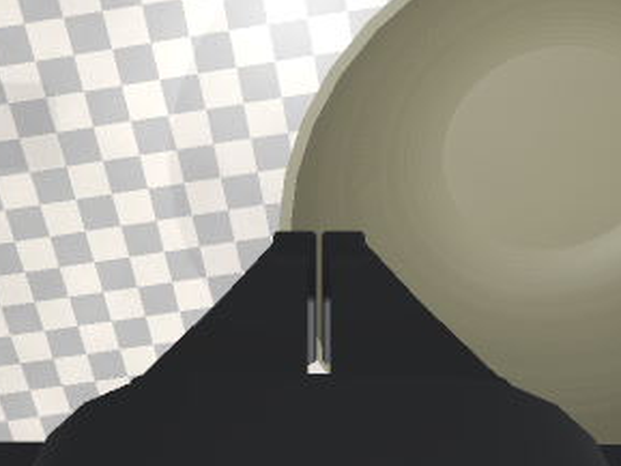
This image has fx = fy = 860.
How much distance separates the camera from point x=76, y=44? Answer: Roughly 24.8 cm.
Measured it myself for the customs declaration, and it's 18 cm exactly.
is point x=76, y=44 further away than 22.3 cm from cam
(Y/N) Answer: N
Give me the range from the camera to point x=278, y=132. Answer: Depth: 19.1 cm.
